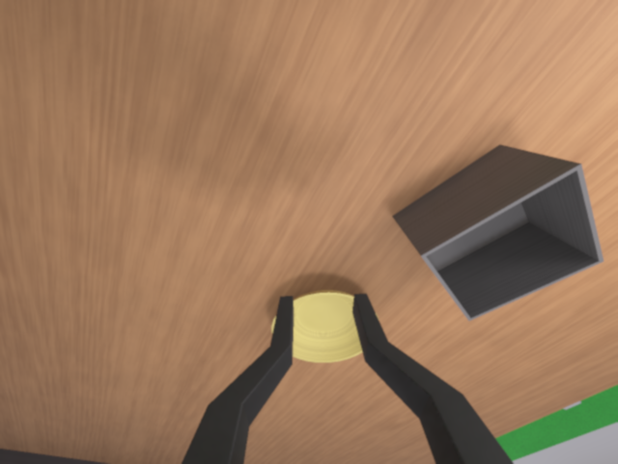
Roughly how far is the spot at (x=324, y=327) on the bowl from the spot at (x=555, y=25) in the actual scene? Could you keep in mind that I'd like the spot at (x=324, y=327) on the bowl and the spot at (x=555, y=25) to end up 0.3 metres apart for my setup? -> ~0.36 metres.
